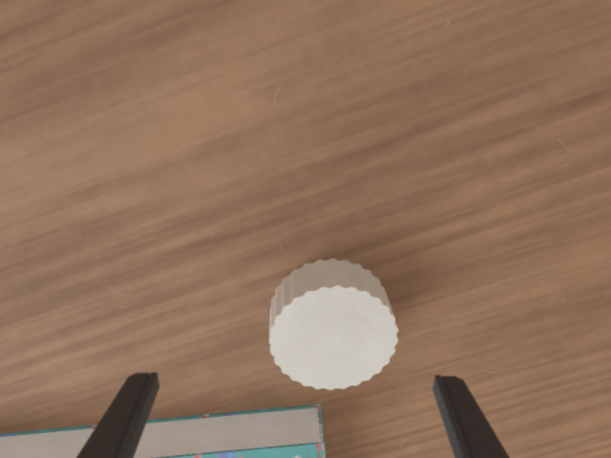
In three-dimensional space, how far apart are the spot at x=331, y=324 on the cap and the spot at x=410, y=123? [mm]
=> approx. 87 mm
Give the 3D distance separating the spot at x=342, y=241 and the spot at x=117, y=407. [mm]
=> approx. 113 mm
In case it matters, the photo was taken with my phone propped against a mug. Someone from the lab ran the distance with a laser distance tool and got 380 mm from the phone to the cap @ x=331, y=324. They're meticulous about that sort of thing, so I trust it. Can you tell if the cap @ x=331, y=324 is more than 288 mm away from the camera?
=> yes
